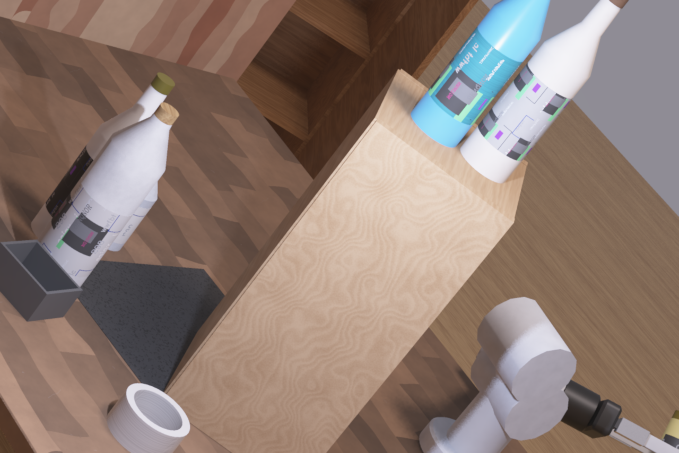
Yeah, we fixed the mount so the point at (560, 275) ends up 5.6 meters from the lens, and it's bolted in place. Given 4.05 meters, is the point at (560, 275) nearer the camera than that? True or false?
False.
